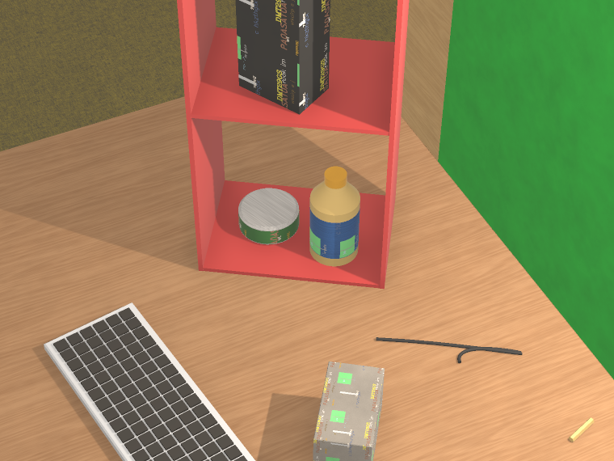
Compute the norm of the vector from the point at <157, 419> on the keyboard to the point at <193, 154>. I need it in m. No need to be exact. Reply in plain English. Between the point at <157, 419> on the keyboard and the point at <193, 154>, the distance is 0.3 m.
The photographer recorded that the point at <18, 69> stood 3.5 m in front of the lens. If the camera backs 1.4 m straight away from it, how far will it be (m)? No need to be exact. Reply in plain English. That comes to 4.9 m.
